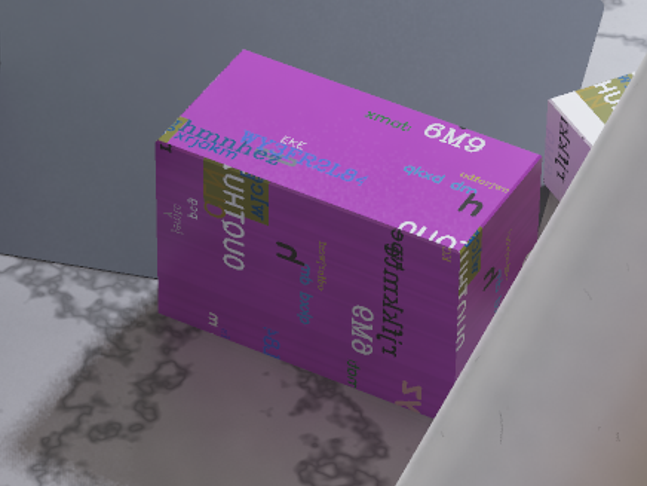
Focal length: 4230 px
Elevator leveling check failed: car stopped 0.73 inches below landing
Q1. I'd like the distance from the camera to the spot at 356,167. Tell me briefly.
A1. Somewhere near 56.8 inches.

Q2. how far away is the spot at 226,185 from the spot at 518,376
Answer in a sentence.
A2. They're about 14.3 inches apart.

